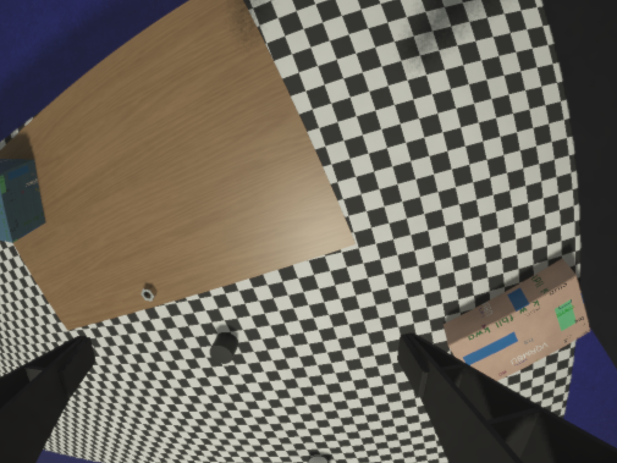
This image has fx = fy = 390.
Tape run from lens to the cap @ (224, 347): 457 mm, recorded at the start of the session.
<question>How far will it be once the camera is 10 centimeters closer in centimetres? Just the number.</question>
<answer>35.7</answer>
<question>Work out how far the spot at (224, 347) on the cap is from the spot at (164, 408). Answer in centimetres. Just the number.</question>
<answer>24.6</answer>
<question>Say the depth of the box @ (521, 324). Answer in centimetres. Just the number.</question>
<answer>37.5</answer>
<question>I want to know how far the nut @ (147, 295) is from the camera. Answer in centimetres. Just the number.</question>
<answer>47.3</answer>
